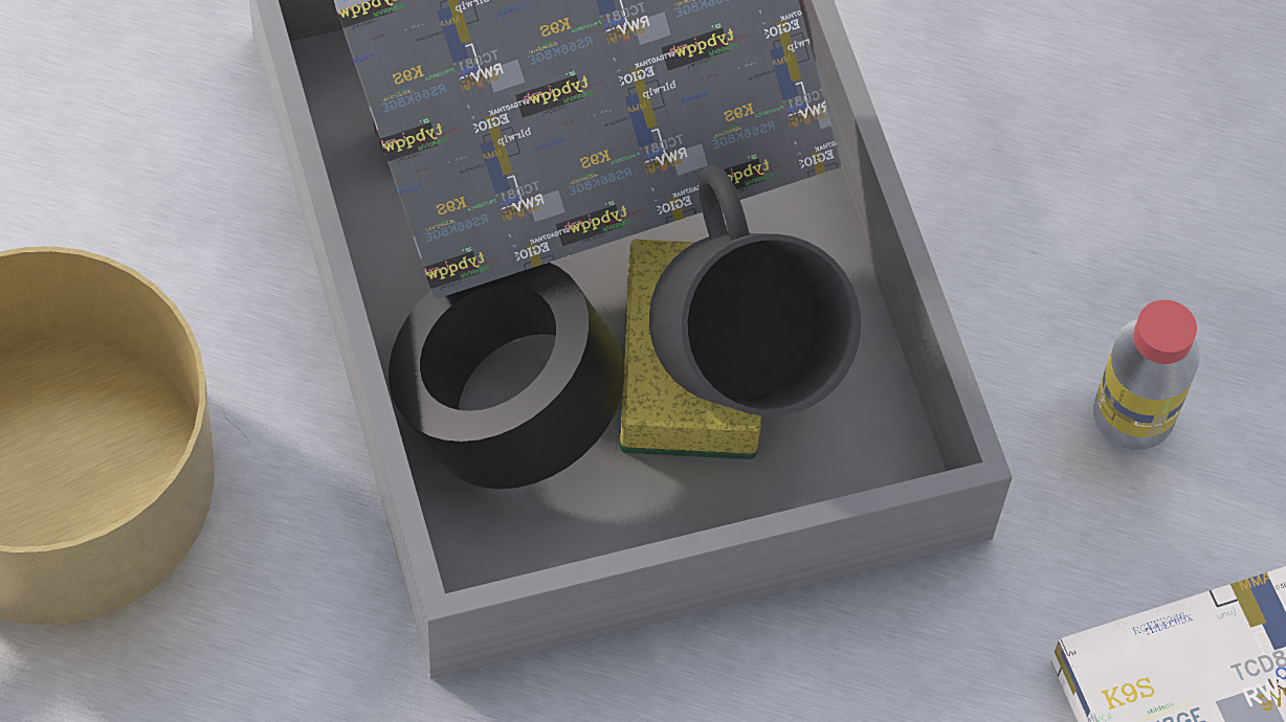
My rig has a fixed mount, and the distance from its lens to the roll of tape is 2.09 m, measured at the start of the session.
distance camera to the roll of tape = 2.09 m
